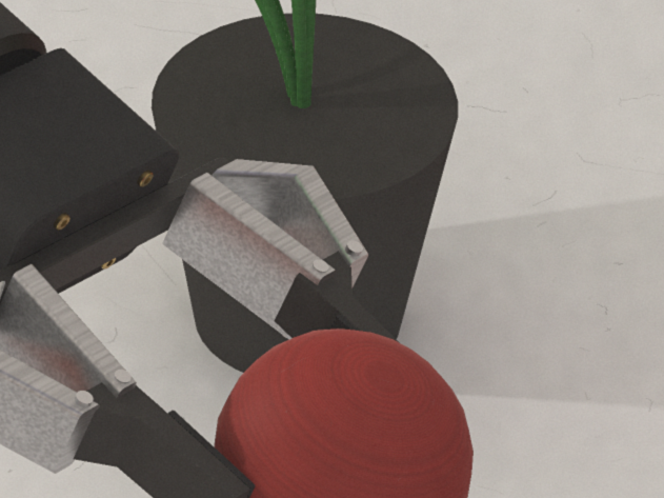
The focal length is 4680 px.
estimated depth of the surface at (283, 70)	1.68 m
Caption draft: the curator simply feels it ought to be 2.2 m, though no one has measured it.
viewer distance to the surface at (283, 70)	1.68 m
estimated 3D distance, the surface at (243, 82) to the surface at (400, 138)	0.06 m
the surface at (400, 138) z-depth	1.67 m
